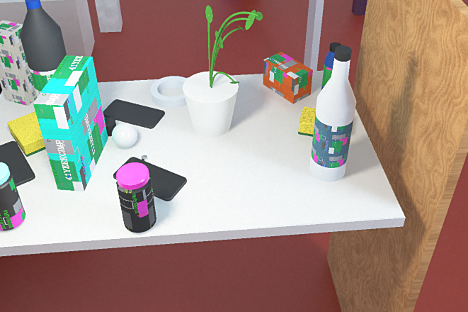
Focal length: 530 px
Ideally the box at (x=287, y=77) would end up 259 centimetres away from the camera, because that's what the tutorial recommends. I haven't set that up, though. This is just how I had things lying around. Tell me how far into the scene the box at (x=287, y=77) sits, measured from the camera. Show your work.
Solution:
Real size: about 13.8 cm
Edge pixels: (263, 64), (310, 91)
Apparent size = sqrt((310 - 263)^2 + (91 - 64)^2) = 54 px
Distance from the camera = focal length * real size / apparent size = 530 * 13.8 / 54 = 135.4 cm
